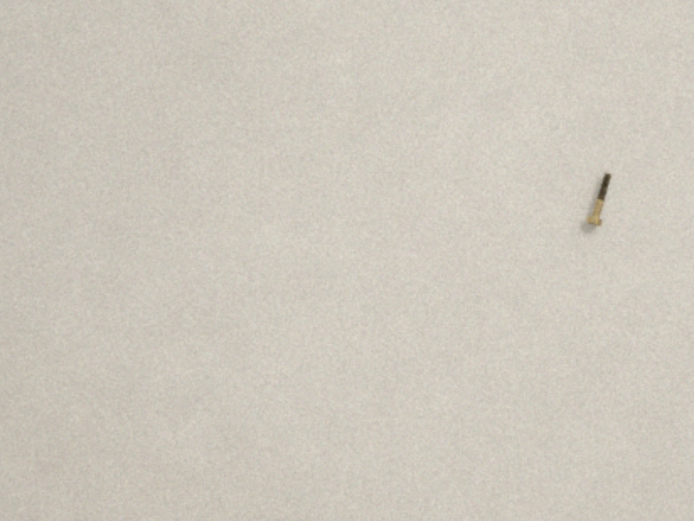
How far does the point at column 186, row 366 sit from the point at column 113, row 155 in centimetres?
8.2 cm
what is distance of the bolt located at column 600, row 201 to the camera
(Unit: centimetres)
34.1 cm
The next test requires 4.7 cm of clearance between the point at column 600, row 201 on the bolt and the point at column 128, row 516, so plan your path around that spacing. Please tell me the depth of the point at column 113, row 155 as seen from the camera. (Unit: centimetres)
36.3 cm
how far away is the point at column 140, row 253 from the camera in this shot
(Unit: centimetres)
36.1 cm
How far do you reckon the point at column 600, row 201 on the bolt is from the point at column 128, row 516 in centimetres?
20.9 cm
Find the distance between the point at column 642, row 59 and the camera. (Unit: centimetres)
34.6 cm
